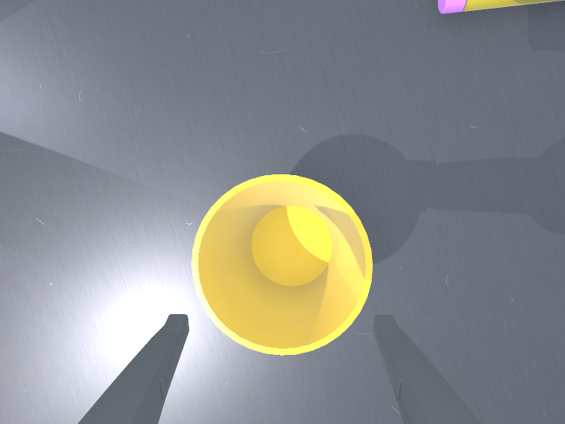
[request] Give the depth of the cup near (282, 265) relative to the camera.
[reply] 9.8 in
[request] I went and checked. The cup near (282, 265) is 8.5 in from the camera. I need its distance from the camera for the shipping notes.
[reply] 8.5 in
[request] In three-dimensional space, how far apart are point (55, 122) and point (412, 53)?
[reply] 8.3 in
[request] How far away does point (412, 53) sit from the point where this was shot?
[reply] 8.2 in
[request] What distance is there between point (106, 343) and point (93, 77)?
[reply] 6.3 in
